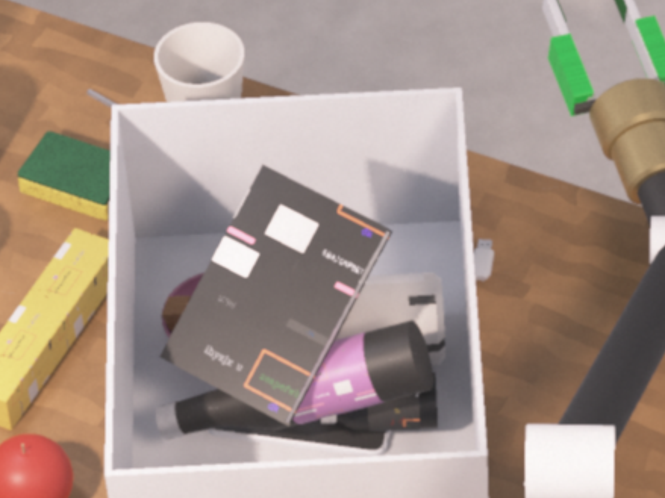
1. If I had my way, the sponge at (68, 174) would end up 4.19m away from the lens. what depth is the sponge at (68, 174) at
3.21m
